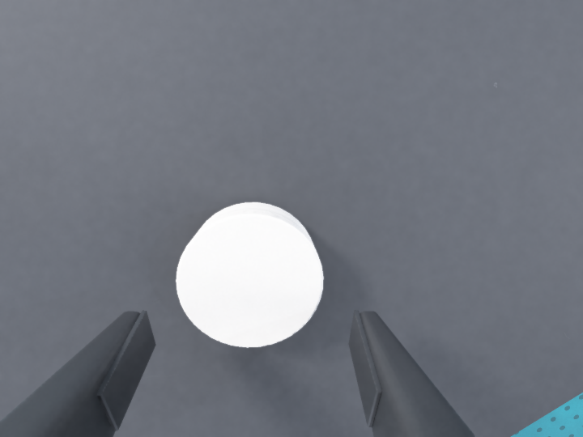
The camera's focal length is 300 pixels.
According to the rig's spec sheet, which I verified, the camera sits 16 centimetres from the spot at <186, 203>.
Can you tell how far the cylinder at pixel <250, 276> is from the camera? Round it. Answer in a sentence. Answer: The range from the camera to the cylinder at pixel <250, 276> is 14 centimetres.
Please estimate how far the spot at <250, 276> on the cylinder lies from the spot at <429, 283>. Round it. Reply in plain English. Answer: Straight-line distance, the spot at <250, 276> on the cylinder to the spot at <429, 283>: 11 centimetres.
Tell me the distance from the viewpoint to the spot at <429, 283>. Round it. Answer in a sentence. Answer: The depth at the spot at <429, 283> is 18 centimetres.
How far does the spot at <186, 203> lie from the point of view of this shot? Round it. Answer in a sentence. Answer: In camera coordinates, the spot at <186, 203> has a depth of 16 centimetres.
